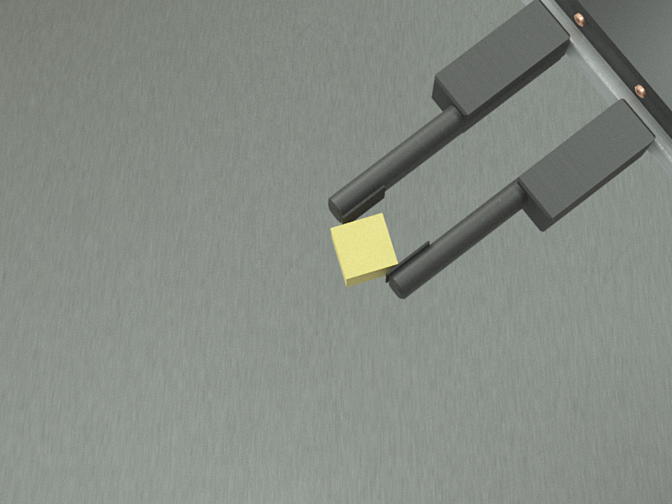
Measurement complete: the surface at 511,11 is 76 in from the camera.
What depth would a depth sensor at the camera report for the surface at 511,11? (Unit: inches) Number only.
76

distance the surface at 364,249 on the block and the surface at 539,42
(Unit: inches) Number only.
3.9

